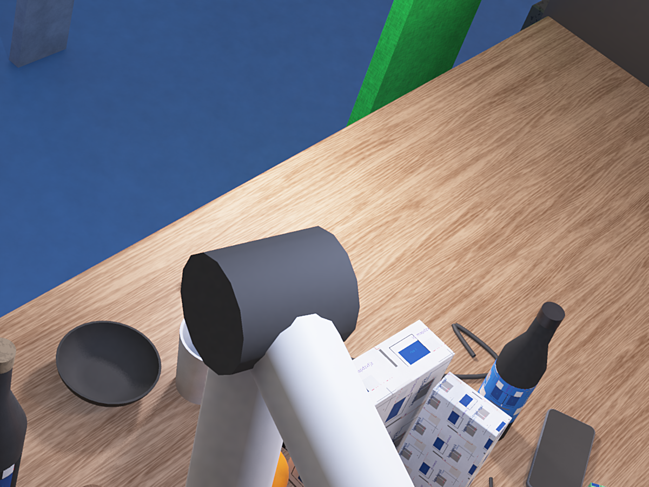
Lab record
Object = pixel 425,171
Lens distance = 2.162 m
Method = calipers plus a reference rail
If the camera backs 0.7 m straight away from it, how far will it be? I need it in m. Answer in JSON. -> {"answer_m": 2.862}
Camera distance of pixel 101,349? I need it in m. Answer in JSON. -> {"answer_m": 1.706}
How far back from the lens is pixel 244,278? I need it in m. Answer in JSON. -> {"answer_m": 1.095}
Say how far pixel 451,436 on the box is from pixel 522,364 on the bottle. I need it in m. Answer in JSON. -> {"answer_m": 0.157}
